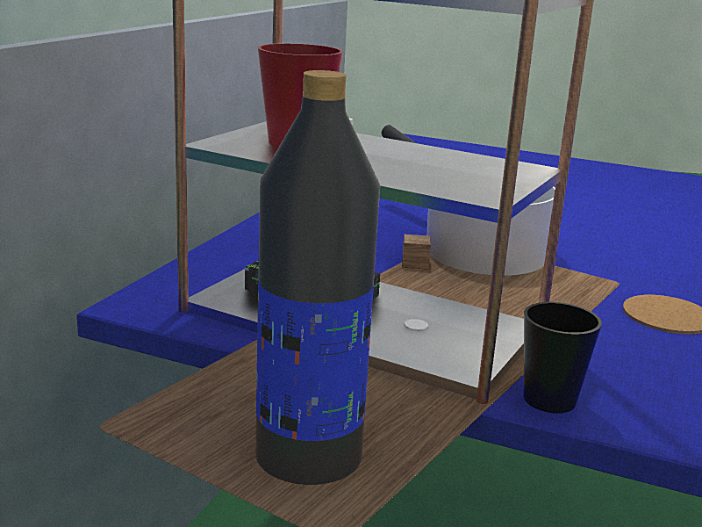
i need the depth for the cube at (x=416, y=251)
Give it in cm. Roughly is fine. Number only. 112
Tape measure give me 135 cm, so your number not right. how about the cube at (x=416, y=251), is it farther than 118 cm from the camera yes
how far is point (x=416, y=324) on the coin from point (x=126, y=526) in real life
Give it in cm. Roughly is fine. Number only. 87
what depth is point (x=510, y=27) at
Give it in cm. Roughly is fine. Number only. 492
